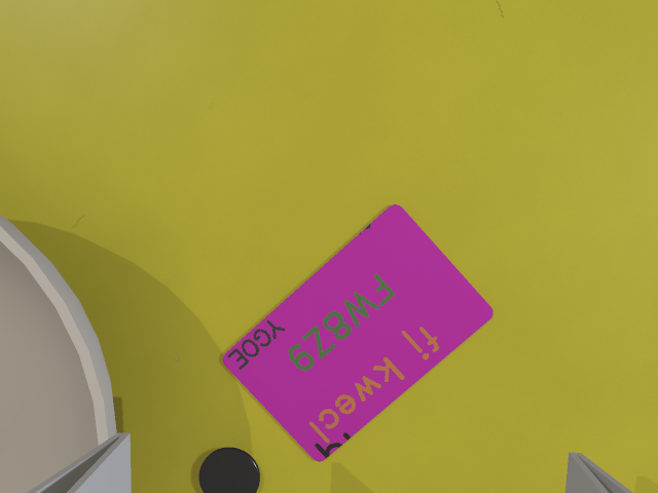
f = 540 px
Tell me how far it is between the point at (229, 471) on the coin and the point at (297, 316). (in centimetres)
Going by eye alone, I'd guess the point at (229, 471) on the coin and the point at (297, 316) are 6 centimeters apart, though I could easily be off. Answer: 6.4
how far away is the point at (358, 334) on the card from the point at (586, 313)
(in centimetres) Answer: 8.1
